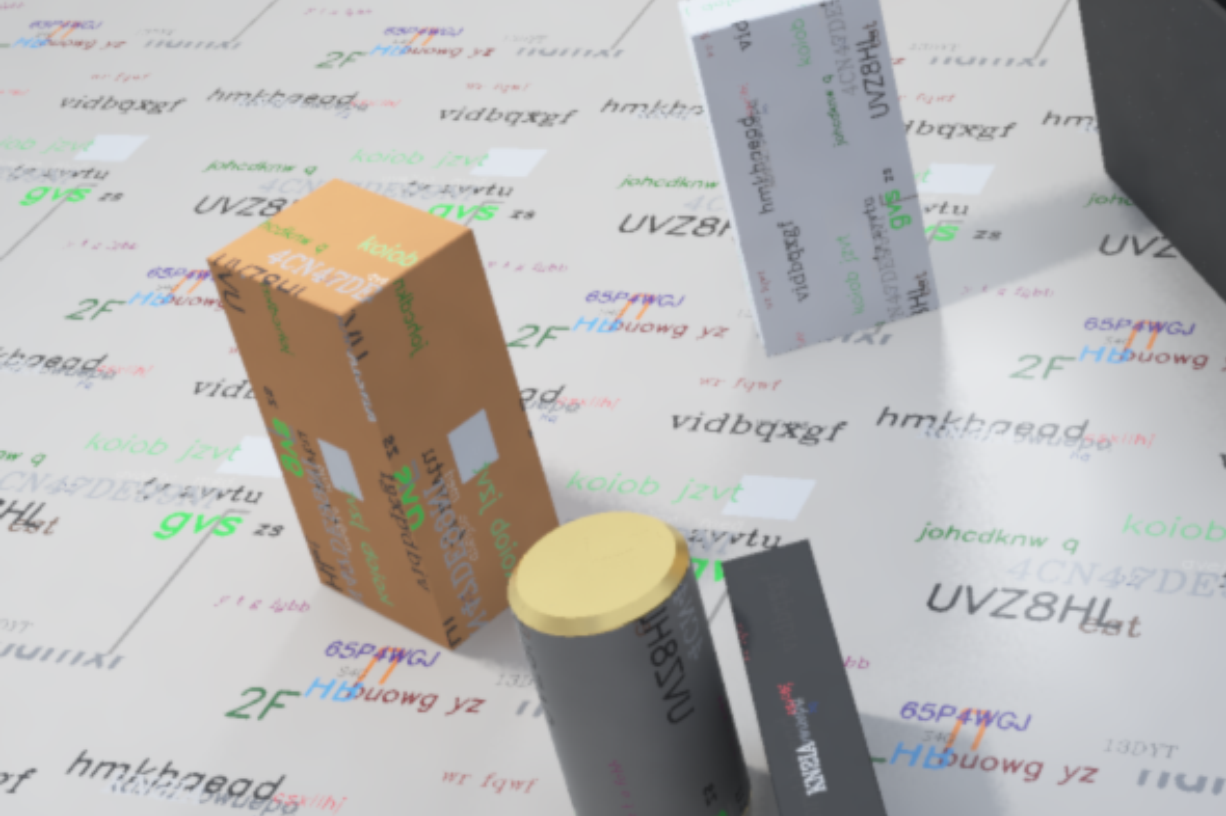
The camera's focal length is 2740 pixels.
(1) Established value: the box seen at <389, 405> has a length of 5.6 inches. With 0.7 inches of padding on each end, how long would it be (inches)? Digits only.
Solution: 7
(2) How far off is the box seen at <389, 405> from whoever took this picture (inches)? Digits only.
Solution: 31
